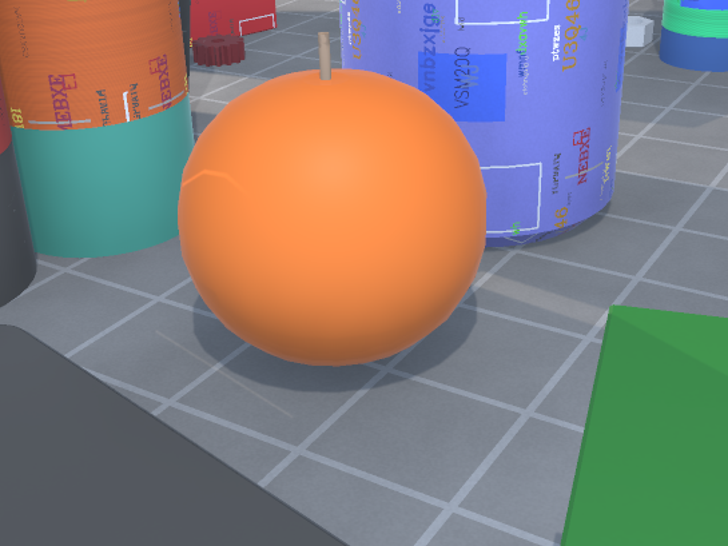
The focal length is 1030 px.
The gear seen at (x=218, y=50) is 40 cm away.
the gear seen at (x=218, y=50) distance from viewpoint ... 40 cm
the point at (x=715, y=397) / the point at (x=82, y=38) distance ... 17.4 cm
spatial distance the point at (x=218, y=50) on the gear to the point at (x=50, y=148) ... 17 cm
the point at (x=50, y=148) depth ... 24.1 cm
